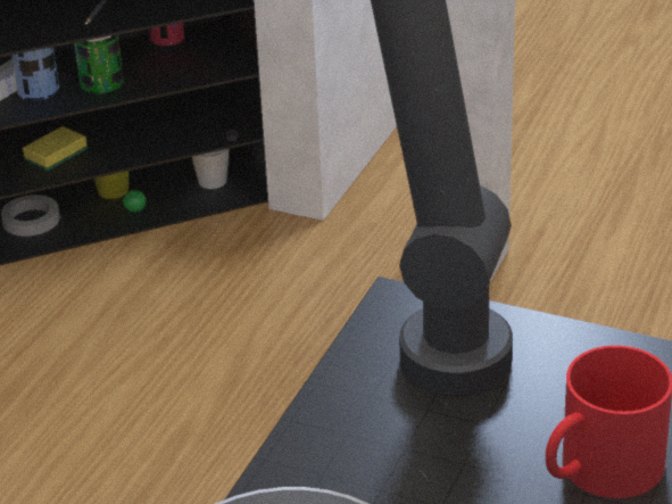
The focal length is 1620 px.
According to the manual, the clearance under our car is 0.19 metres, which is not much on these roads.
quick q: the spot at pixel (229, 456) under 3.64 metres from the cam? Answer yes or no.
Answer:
yes
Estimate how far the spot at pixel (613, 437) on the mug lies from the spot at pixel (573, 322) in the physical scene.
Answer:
0.25 metres
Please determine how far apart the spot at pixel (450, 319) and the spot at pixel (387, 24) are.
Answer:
0.3 metres
